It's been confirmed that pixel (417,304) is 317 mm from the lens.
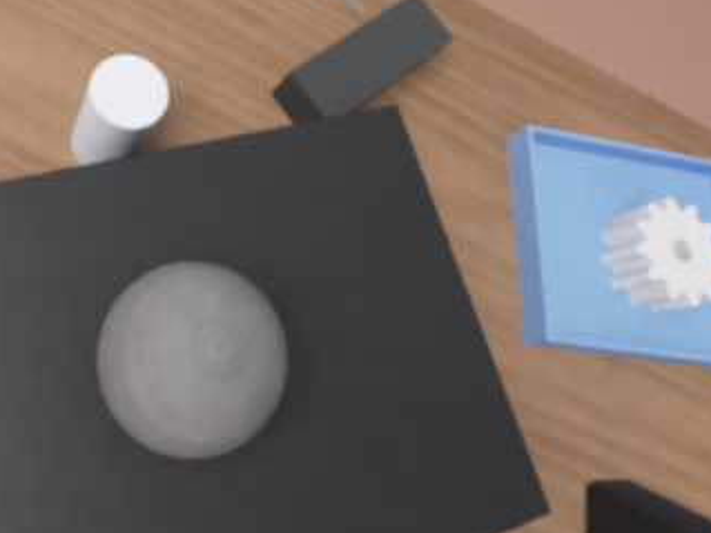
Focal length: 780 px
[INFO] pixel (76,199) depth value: 262 mm
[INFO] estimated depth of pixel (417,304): 317 mm
